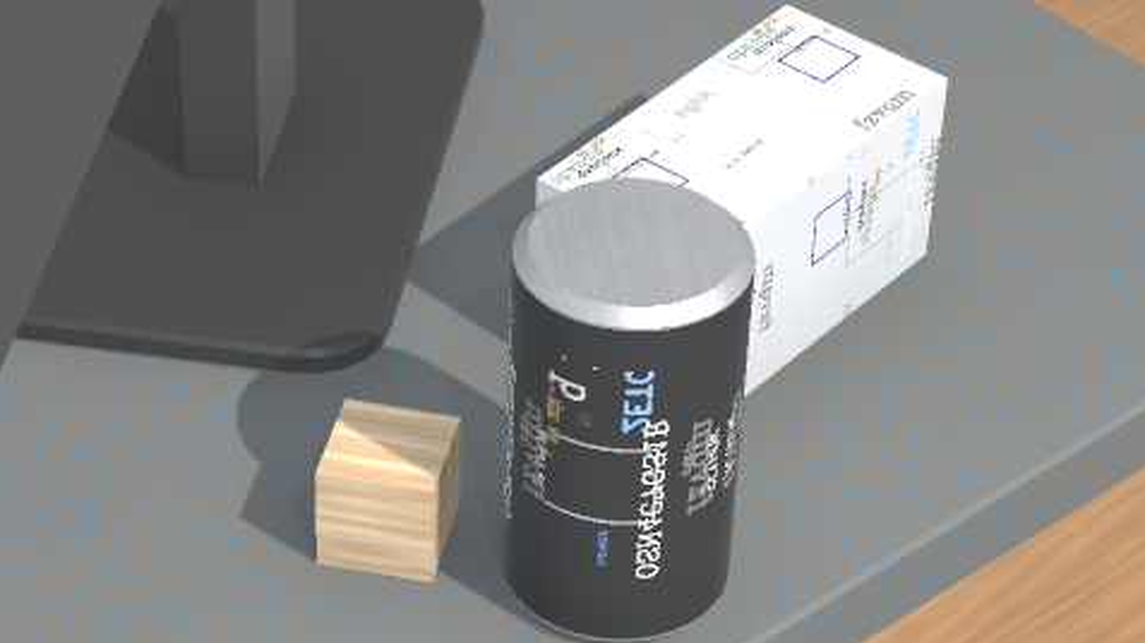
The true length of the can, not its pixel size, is 5.2 inches.
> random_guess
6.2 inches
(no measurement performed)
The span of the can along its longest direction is 5.2 inches.
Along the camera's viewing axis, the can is 39.6 inches out.
